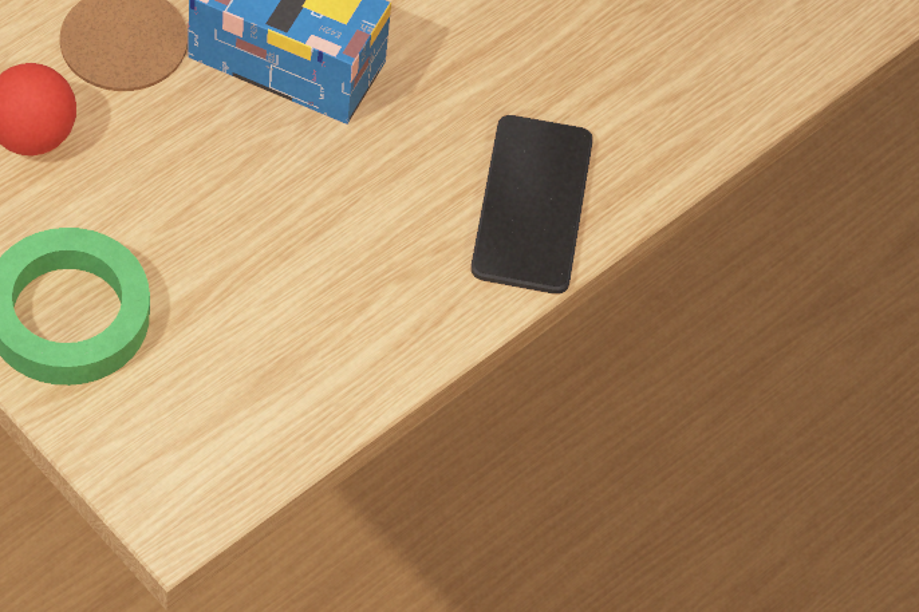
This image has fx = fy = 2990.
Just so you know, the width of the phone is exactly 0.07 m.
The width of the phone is 0.07 m.
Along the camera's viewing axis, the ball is 2.12 m out.
